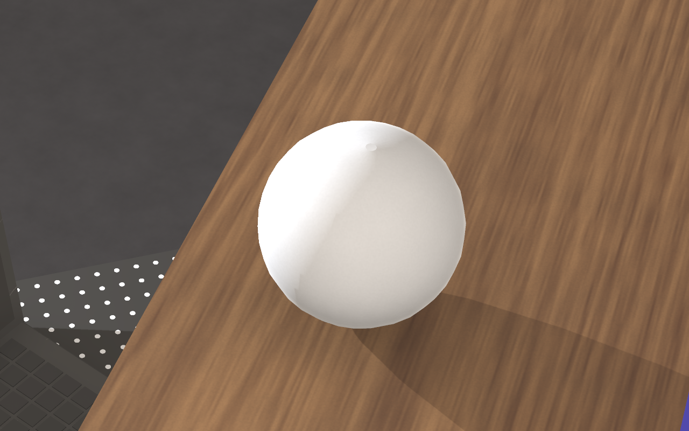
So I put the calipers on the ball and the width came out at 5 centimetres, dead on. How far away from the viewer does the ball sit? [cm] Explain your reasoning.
Real size = 5.0 cm (given)
Endpoints: (268, 178), (454, 270)
Size in the image = sqrt((454 - 268)^2 + (270 - 178)^2) = 208 px
Focal length: about 1760 px
Depth = focal length * real size / size in the image = 1760 * 5.0 / 208 = 42.3 cm
